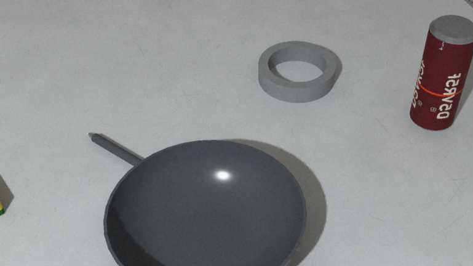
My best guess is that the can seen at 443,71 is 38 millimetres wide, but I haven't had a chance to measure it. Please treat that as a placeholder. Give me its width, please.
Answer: 51 millimetres
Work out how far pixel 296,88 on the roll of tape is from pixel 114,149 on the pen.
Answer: 232 millimetres
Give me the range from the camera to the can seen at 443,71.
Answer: 677 millimetres
